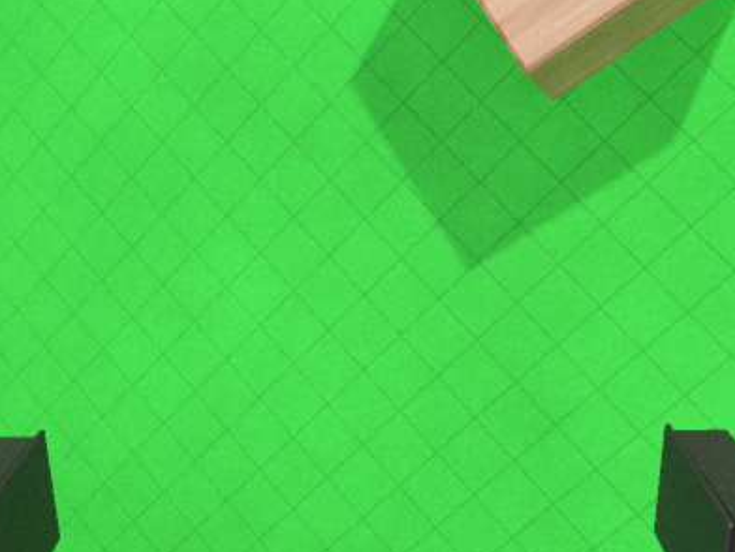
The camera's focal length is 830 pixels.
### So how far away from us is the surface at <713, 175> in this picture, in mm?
158 mm

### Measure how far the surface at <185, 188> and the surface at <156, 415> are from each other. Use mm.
55 mm

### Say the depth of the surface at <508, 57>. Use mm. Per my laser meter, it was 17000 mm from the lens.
It looks closer to 167 mm, so I'd double-check that 17000 mm.

